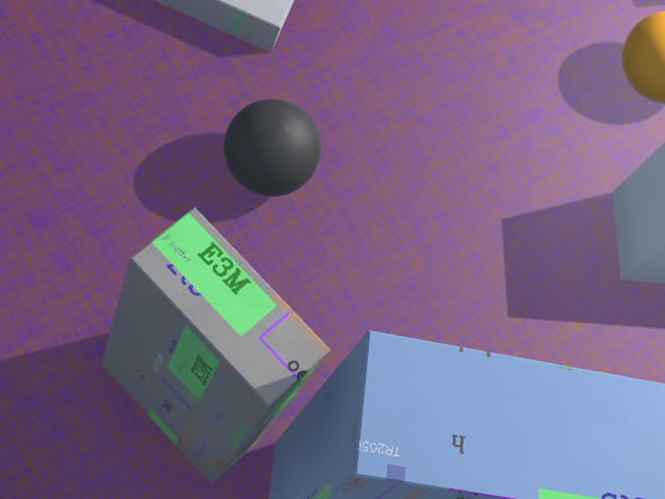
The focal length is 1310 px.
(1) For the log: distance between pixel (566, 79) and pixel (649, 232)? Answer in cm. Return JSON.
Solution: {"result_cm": 13.5}
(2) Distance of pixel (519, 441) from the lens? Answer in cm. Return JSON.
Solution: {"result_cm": 54.4}
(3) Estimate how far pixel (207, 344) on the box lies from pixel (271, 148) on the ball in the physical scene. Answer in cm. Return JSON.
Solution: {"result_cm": 19.1}
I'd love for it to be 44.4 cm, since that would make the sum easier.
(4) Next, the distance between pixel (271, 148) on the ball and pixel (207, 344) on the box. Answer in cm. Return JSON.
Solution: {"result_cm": 19.1}
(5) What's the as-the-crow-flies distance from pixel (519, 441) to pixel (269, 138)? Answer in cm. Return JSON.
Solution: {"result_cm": 26.2}
